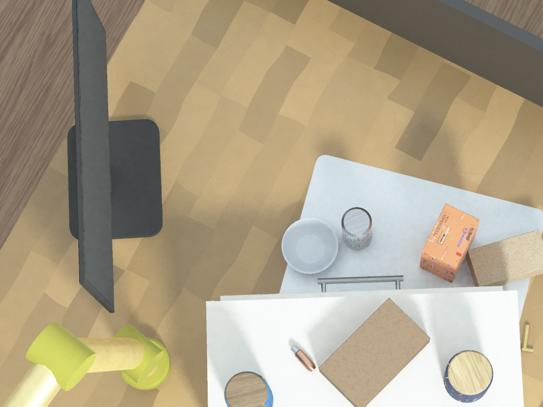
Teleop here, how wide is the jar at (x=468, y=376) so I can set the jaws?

0.08m

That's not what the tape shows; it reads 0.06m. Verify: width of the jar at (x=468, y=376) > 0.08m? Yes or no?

no

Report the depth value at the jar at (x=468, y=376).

2.21m

